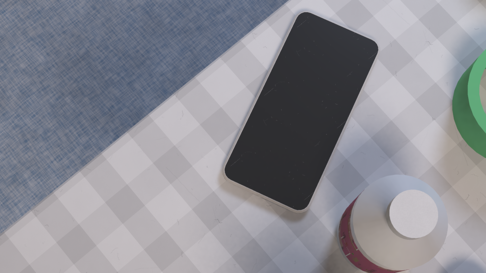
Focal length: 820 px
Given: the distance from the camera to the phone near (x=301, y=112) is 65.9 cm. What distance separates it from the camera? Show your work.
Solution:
Distance: about 65.9 cm (your figure)
So the depth is 65.9 cm.
